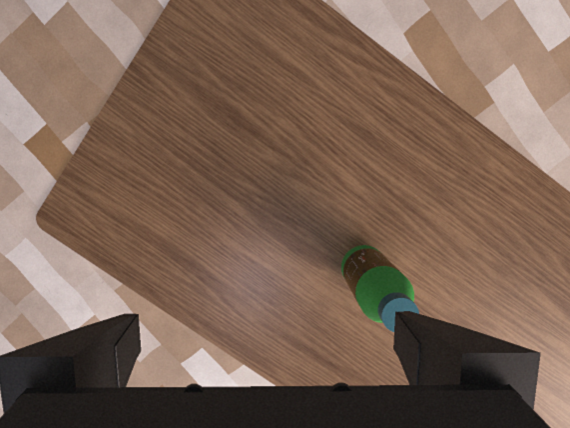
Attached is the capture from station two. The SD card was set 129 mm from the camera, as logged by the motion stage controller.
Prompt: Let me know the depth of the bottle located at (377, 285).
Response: 368 mm

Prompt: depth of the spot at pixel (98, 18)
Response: 428 mm

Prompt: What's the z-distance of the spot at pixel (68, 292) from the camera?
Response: 474 mm

